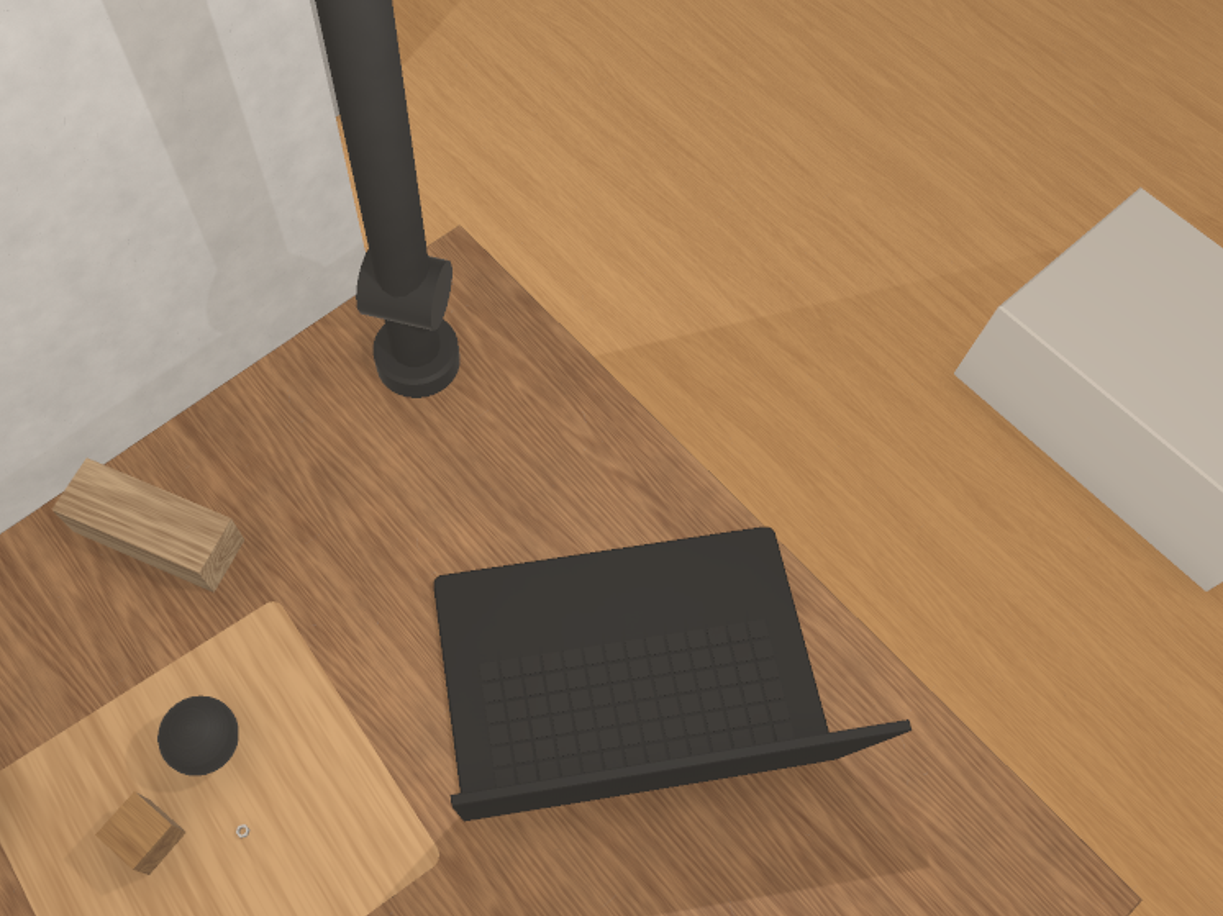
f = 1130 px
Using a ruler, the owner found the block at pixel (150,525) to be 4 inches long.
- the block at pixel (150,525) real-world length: 4 inches
